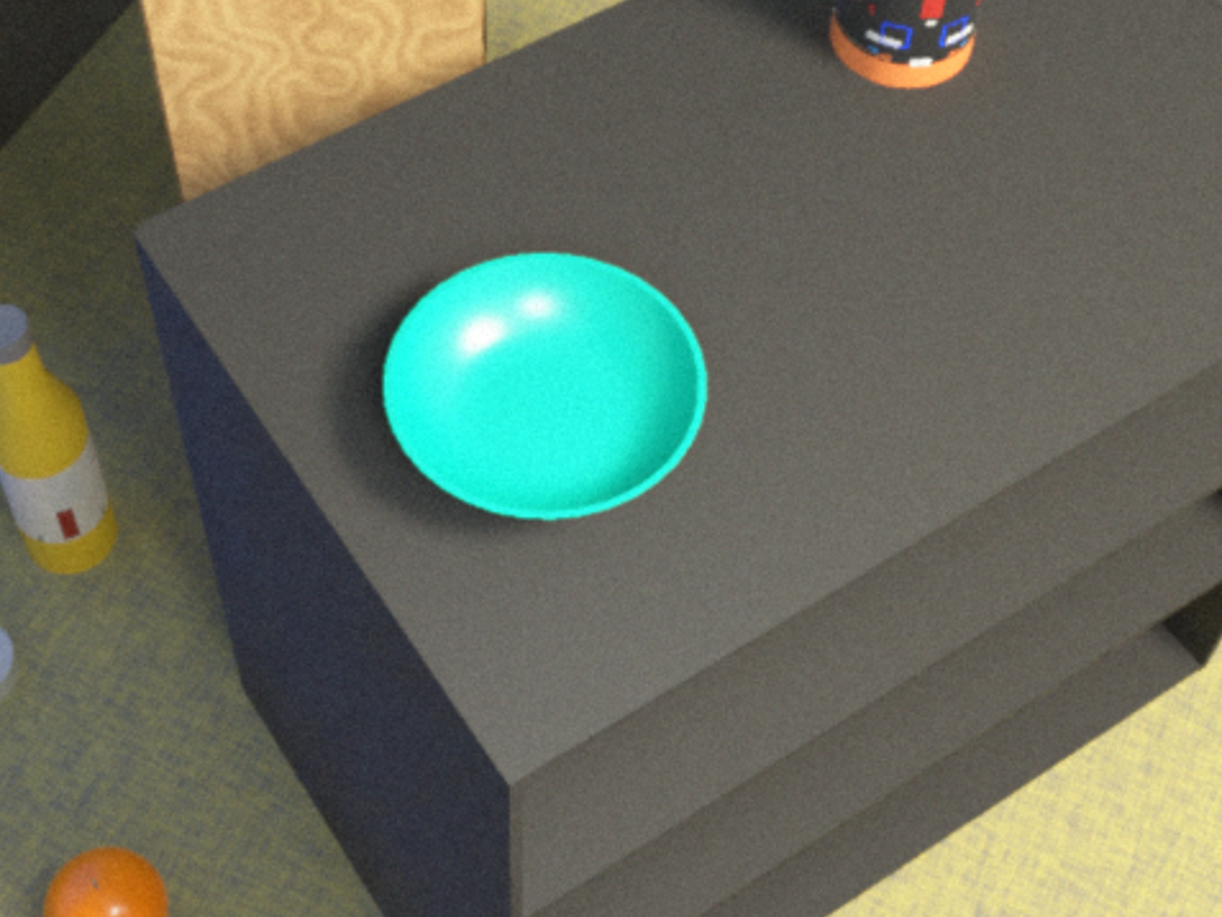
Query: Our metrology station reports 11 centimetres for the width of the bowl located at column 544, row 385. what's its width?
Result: 11 centimetres.
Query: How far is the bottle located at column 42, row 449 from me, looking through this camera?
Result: 103.2 centimetres.
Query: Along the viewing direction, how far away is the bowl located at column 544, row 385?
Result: 73.9 centimetres.
